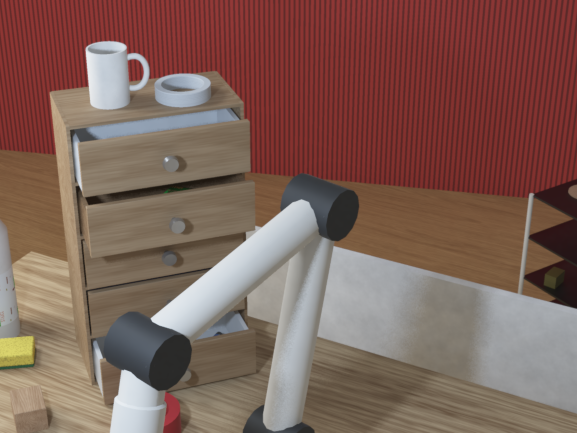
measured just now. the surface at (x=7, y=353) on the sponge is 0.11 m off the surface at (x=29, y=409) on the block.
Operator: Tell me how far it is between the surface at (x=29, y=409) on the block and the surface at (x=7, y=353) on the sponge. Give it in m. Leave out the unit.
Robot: 0.11
